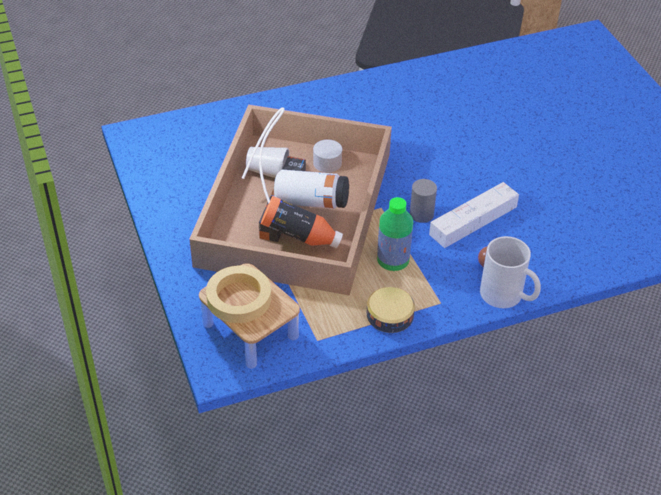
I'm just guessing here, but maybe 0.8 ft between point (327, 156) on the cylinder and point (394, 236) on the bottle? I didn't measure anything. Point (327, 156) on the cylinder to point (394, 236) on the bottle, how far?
About 1 ft
